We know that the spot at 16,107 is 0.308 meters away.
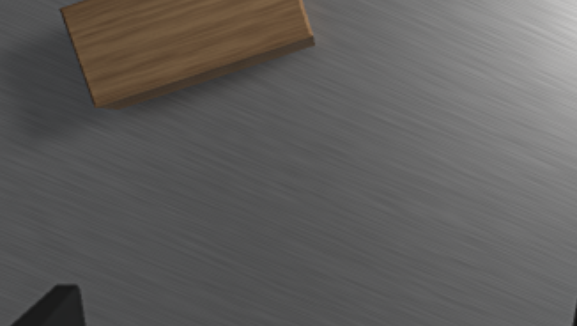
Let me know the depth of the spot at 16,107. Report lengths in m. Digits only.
0.308

